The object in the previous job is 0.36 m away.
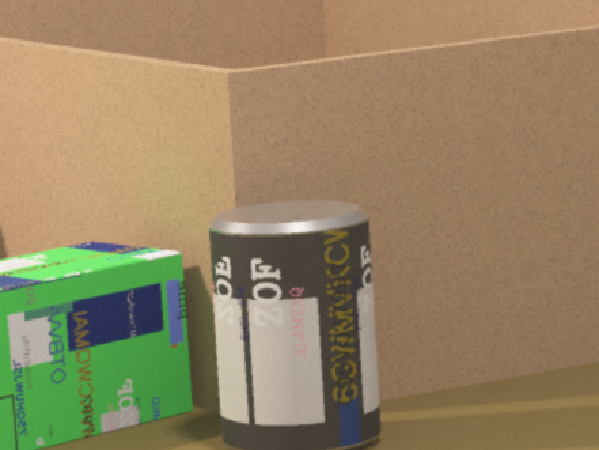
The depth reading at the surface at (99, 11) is 2.24 m.
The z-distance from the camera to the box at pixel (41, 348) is 1.62 m.
